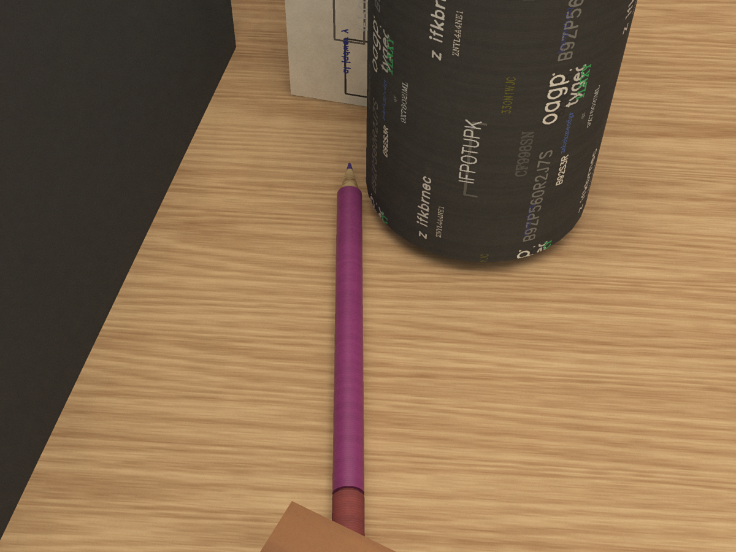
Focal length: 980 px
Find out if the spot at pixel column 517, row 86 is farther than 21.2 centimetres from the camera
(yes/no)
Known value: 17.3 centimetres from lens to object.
no
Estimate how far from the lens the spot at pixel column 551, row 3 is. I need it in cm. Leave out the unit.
16.1
